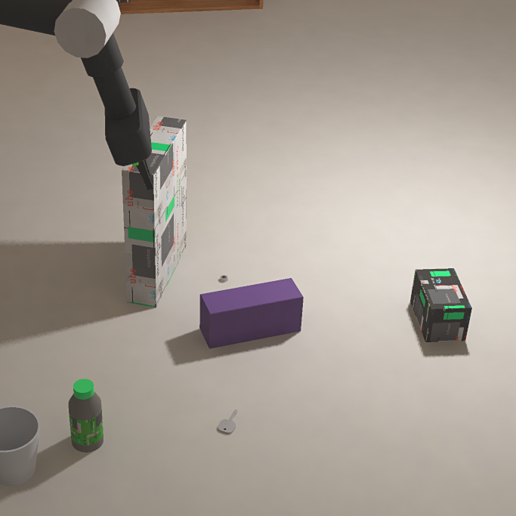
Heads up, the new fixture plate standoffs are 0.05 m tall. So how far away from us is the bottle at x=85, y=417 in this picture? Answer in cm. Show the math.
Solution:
Real span ≈ 4.6 cm
Endpoints: (70, 416), (101, 414)
Span in the image = √((101 − 70)² + (416 − 414)²) = 31 px
Focal length ≈ 1020 px
Distance = focal length × real span ÷ span in the image = 1020 × 4.6 ÷ 31 = 151.4 cm
